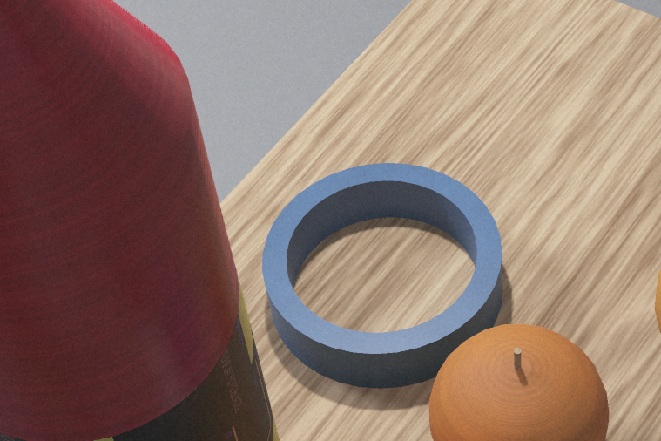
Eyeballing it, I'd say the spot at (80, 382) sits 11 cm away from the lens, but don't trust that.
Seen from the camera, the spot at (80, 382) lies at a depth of 38.3 cm.
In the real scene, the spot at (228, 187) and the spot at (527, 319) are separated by 109 cm, point to point.
